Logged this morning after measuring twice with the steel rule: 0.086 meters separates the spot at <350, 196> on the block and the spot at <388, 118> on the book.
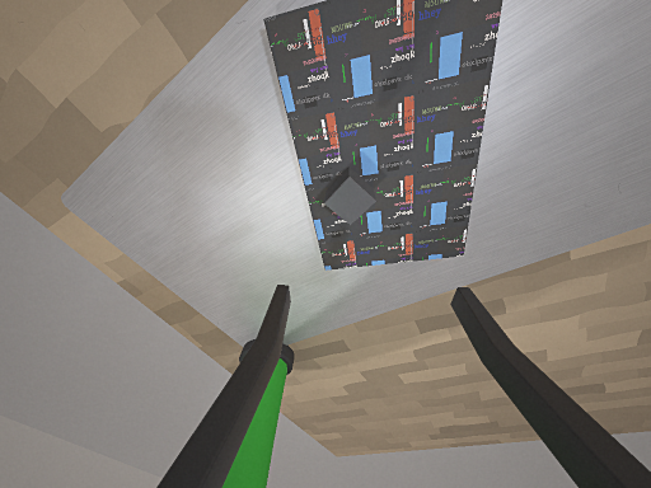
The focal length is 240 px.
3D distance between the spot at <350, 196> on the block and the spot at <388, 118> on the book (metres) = 0.086
